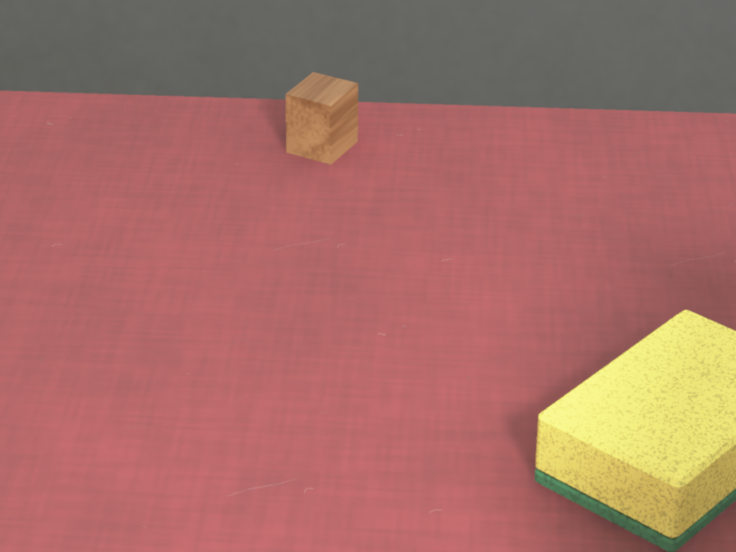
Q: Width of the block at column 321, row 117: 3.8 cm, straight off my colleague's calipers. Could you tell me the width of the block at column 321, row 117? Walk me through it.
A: Real span ≈ 3.8 cm (given)
So the width is 3.8 cm.
